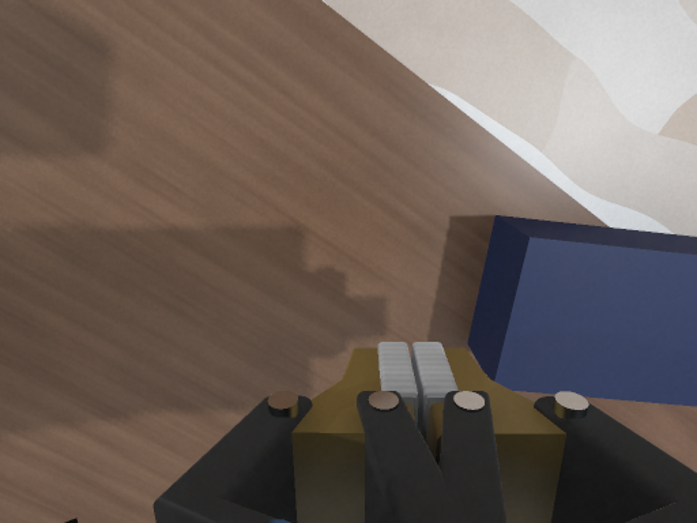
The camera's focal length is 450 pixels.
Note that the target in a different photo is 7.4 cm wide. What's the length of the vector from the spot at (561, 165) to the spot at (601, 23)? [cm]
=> 3.5
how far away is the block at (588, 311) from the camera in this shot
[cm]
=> 11
